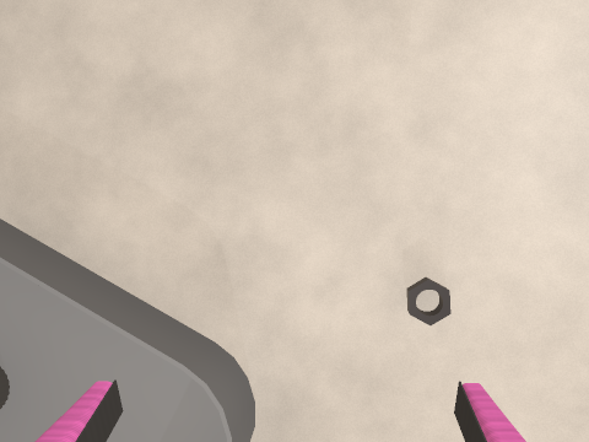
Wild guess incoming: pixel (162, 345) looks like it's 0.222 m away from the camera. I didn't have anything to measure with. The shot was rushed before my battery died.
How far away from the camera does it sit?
About 0.196 m
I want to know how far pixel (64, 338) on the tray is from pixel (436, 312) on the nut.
About 0.201 m
